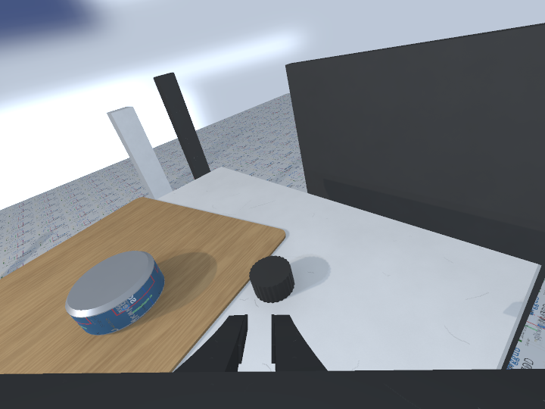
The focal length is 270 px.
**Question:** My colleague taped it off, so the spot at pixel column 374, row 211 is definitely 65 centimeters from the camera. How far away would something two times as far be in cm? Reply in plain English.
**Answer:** Going by the figure you gave, it's 130 cm.

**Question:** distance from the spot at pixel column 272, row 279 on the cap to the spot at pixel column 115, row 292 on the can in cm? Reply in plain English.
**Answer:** I get 14.4 cm.

